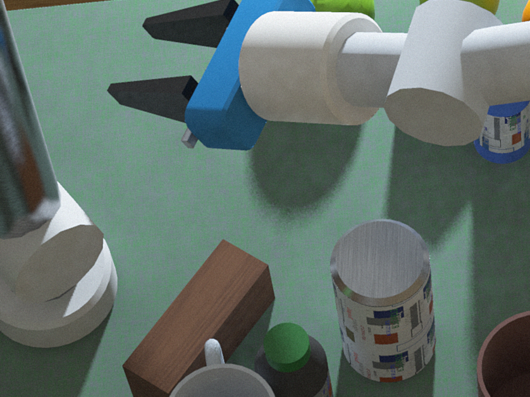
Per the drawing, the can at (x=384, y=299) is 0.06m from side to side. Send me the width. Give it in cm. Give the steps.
Physical size = 6.0 cm (given)
No estimate is needed, so the answer is 6.0 cm.
